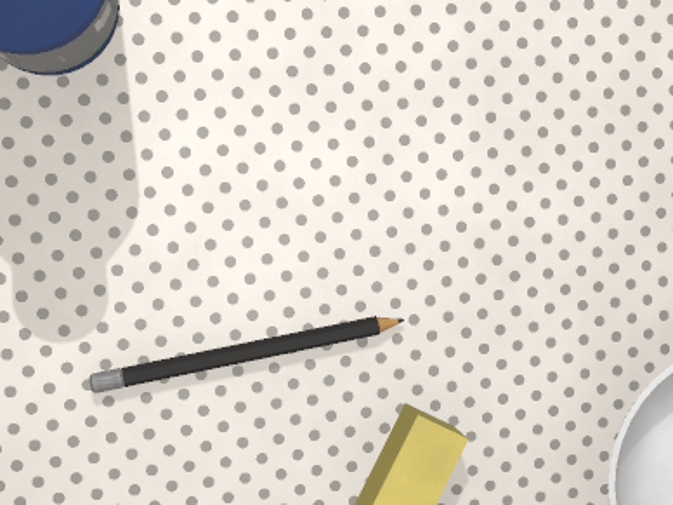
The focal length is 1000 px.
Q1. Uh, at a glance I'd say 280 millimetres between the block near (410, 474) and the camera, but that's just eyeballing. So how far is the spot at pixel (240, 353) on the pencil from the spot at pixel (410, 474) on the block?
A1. 87 millimetres

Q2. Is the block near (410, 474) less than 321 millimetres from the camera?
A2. No

